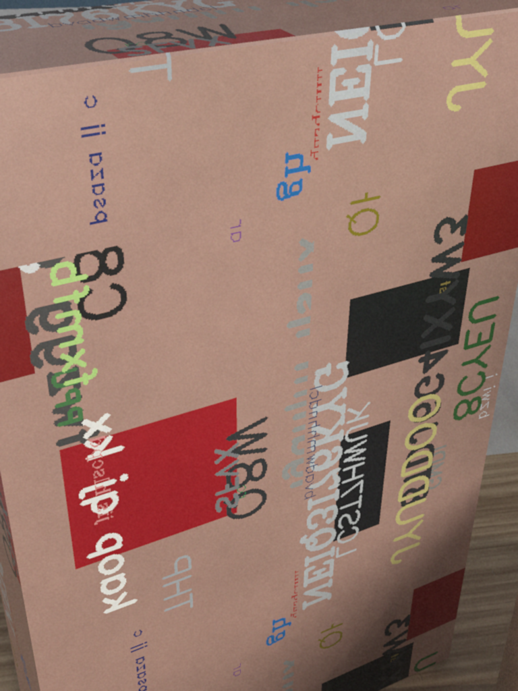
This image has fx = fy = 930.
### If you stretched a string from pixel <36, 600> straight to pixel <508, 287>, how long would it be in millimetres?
189 millimetres

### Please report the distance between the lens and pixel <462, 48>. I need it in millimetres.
264 millimetres

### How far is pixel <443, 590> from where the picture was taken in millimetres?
402 millimetres

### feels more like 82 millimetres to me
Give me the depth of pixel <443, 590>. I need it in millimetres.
402 millimetres

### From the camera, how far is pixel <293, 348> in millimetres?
290 millimetres

